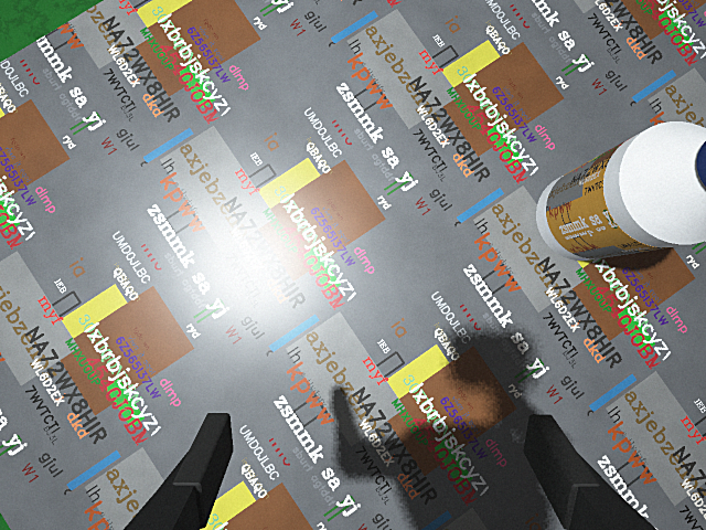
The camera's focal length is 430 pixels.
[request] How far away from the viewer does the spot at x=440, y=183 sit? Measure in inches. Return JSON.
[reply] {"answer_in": 12}
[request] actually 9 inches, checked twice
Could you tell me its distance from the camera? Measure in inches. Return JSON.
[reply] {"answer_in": 9}
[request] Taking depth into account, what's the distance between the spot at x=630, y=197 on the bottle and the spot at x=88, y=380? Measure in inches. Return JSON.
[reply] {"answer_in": 10}
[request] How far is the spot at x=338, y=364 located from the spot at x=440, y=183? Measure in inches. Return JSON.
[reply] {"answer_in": 4}
